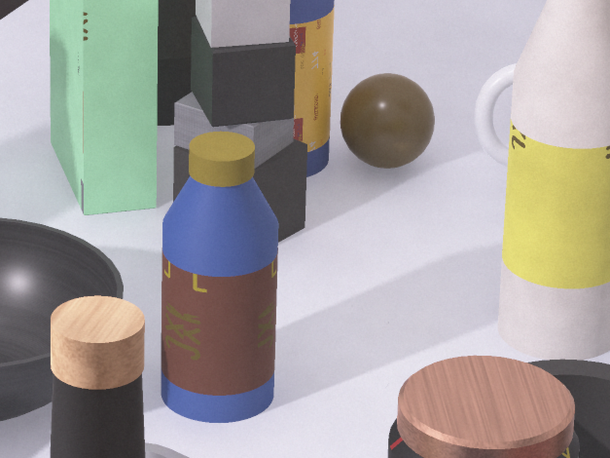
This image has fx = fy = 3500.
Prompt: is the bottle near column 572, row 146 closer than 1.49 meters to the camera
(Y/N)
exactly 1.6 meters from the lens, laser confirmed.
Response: N

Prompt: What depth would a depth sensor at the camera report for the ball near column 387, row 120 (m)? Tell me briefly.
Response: The camera sees the ball near column 387, row 120 at a depth of 1.79 meters.

